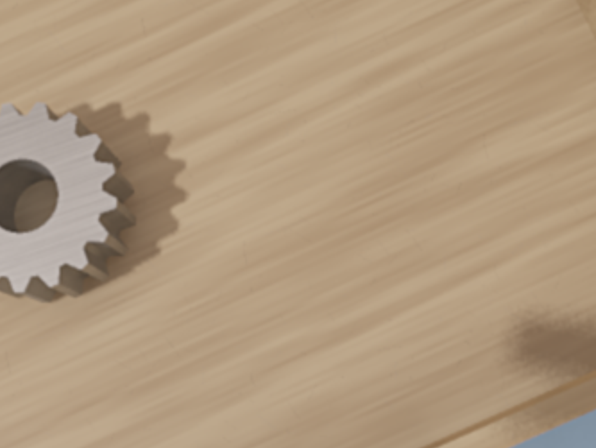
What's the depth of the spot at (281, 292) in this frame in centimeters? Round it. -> 25 cm
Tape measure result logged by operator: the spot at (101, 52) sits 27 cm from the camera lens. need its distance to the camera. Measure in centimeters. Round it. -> 27 cm
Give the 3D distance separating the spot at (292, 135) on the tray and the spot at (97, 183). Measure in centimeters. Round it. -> 5 cm
